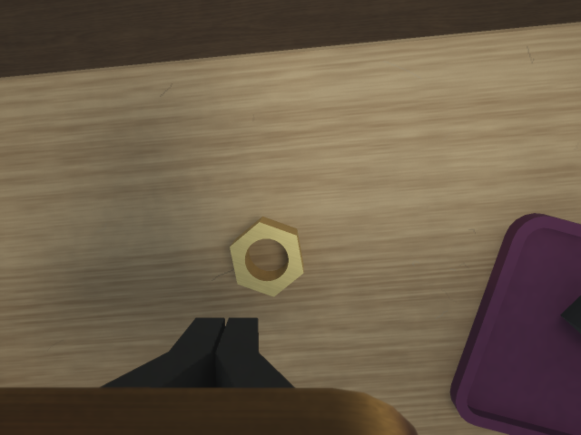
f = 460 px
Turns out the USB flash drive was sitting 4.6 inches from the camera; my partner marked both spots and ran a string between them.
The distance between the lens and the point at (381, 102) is 10.3 inches.
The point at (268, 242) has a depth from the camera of 11 inches.
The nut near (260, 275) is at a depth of 10.6 inches.
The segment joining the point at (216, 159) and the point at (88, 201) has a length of 3.3 inches.
